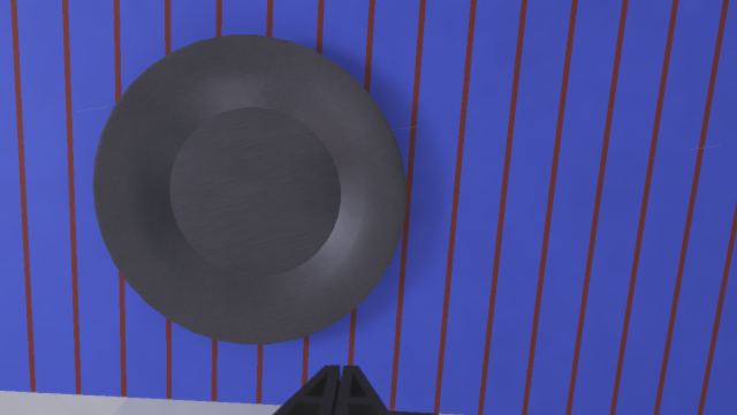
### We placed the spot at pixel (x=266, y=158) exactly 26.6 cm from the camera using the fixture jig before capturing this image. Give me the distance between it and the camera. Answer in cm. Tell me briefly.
Relative to the camera, the spot at pixel (x=266, y=158) sits at a depth of 26.6 cm.

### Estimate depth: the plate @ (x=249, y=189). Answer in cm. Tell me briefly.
The distance from the camera to the plate @ (x=249, y=189) is 26.9 cm.

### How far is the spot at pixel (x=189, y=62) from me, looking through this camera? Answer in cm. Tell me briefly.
In camera coordinates, the spot at pixel (x=189, y=62) has a depth of 24.8 cm.

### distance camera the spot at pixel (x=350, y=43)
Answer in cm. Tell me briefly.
Relative to the camera, the spot at pixel (x=350, y=43) sits at a depth of 26 cm.

